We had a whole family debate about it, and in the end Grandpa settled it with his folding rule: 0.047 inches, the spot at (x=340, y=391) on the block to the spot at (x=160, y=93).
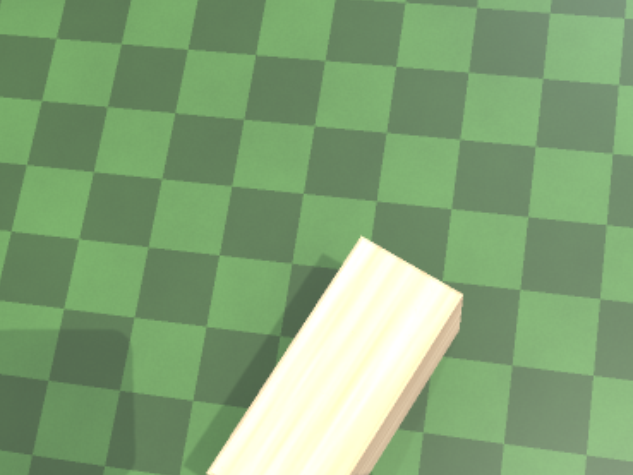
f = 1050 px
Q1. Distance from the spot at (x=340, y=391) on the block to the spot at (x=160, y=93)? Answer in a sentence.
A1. Roughly 4.8 inches. The 0.047 inches figure must have the wrong number or unit.

